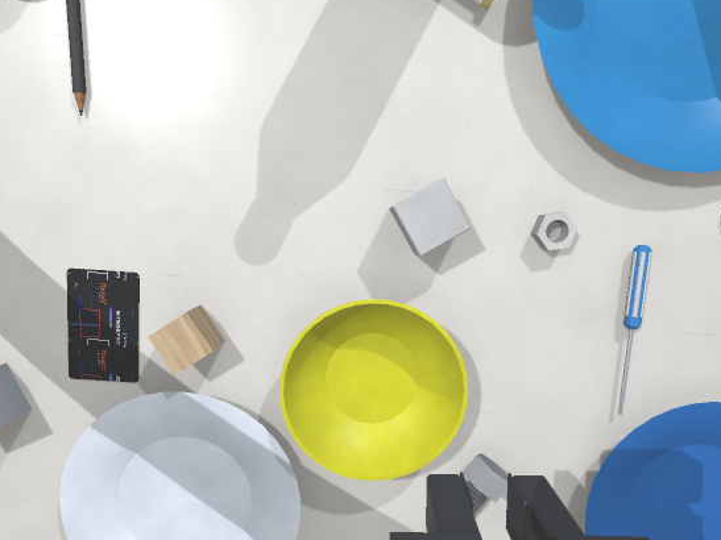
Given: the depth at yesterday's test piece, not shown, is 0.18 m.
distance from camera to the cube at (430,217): 0.328 m
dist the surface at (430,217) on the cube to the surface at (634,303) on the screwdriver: 0.17 m
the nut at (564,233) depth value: 0.361 m
